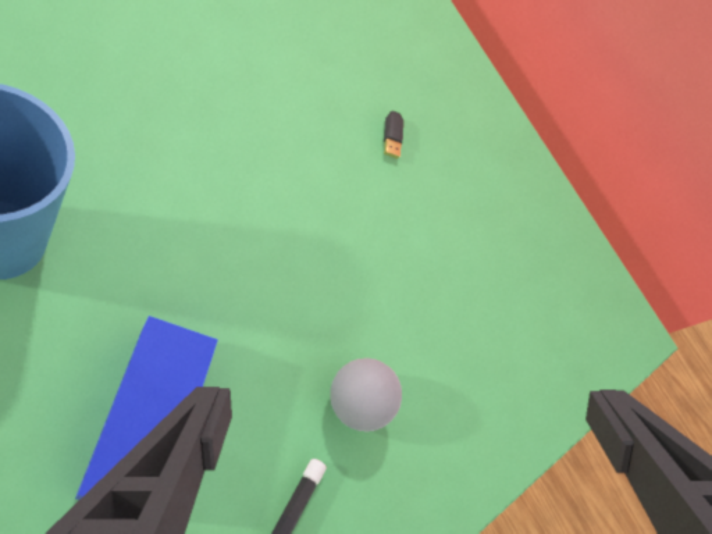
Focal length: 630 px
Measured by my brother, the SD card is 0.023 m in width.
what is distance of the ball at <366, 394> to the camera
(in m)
0.354
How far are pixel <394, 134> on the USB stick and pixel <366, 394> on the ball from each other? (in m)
0.214
